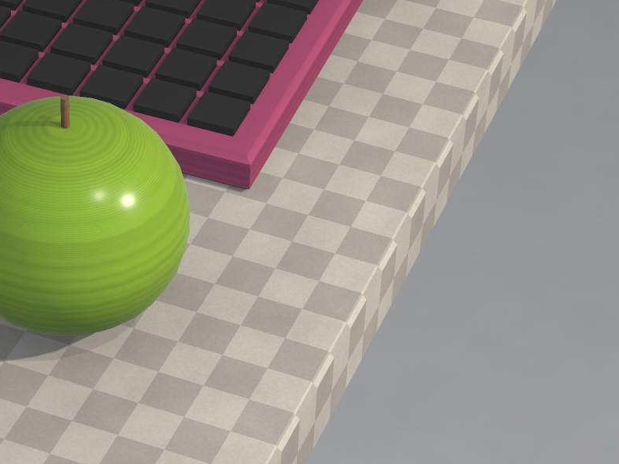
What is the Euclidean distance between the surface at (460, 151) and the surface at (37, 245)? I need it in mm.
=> Roughly 196 millimeters
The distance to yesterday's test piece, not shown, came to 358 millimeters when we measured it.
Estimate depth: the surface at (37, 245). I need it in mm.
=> Roughly 636 millimeters
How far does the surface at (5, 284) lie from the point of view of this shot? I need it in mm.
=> Roughly 645 millimeters
